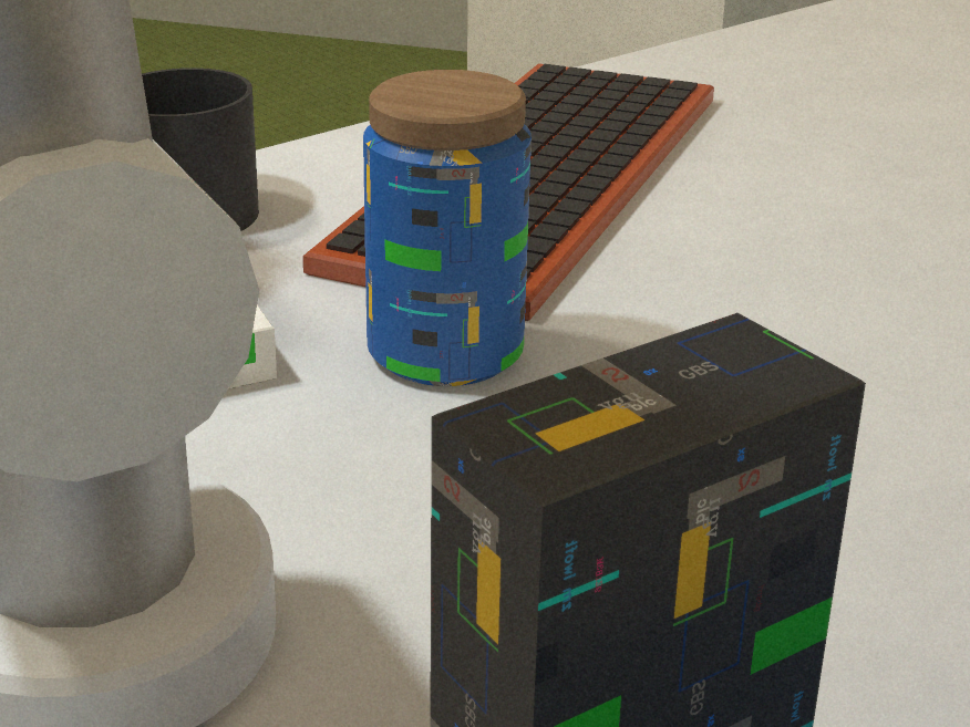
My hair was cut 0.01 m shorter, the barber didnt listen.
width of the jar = 0.073 m.
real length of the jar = 0.145 m.
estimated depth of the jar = 0.631 m.
